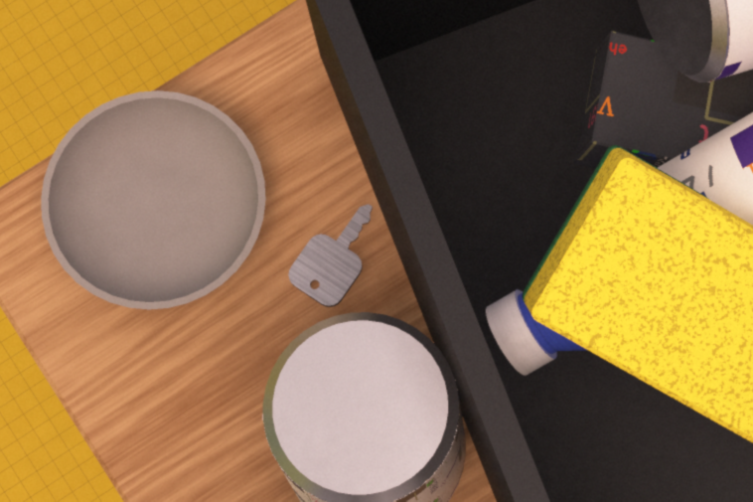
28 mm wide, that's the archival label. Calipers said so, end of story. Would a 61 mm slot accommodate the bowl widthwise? No
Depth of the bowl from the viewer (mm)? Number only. 1270
